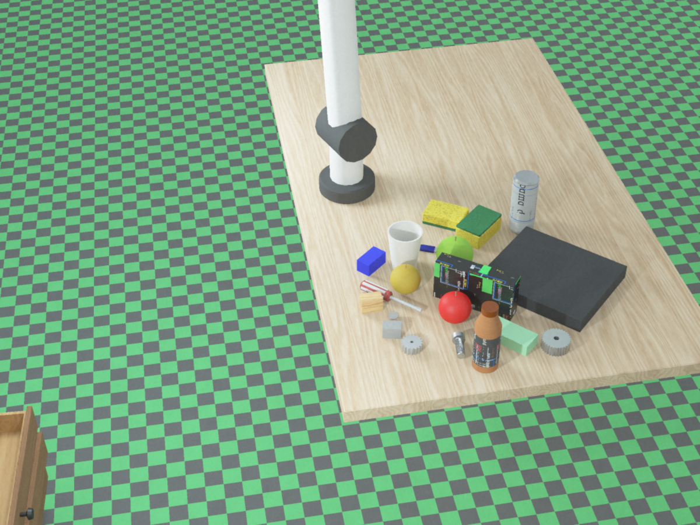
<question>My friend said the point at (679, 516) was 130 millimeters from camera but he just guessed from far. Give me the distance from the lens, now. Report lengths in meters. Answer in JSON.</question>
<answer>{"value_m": 2.87}</answer>
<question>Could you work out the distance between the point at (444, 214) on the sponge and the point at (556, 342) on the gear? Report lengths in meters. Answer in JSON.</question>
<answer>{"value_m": 0.42}</answer>
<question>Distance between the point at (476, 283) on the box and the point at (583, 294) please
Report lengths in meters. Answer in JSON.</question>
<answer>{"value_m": 0.21}</answer>
